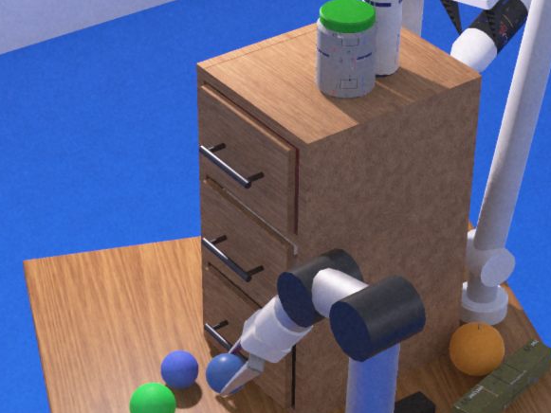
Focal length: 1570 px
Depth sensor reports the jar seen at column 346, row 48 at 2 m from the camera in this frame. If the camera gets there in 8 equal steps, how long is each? That would be 0.25 m.
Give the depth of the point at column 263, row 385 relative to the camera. 2.26 m from the camera.
